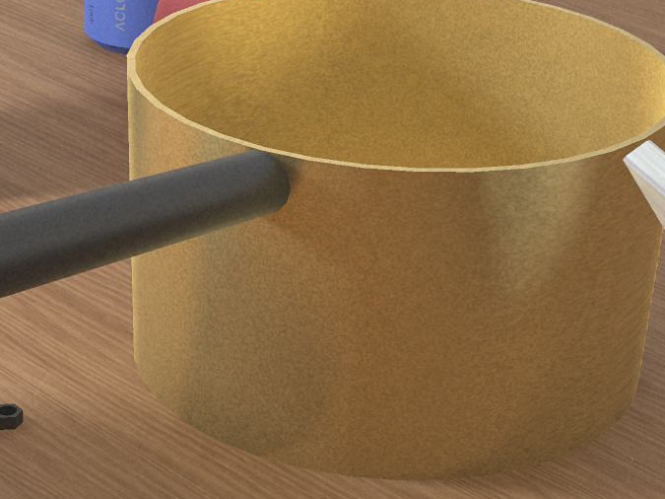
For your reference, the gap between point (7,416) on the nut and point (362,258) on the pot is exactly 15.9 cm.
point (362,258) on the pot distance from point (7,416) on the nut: 15.9 cm
